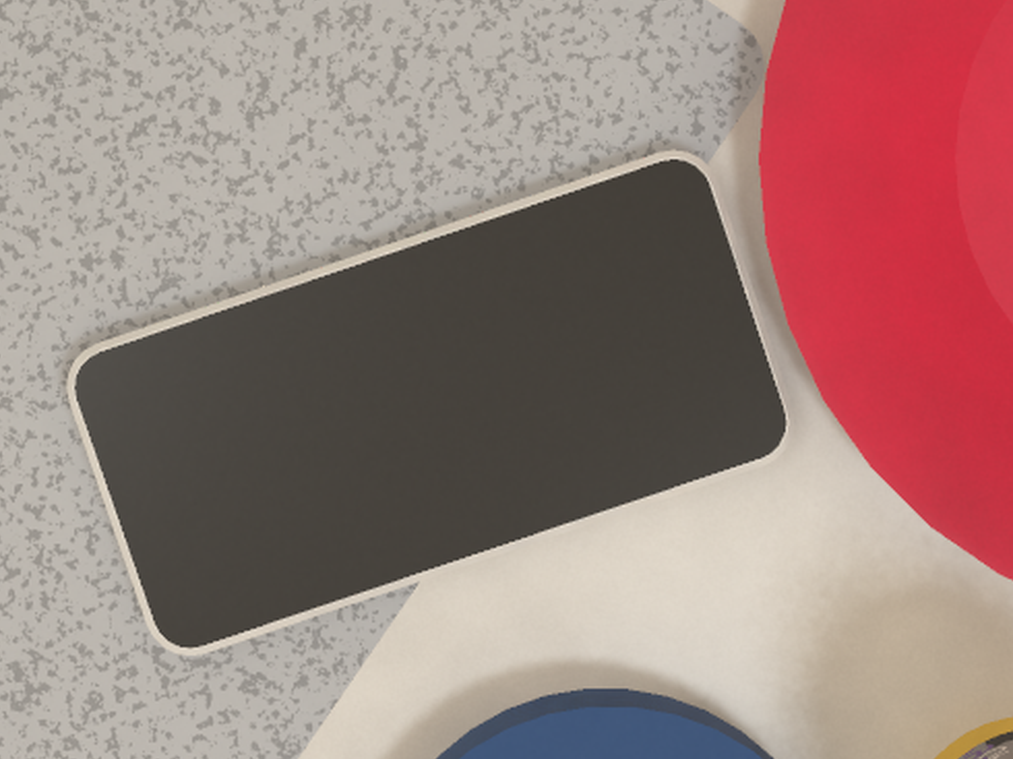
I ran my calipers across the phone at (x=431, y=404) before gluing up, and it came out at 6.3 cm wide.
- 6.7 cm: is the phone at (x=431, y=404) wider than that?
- no
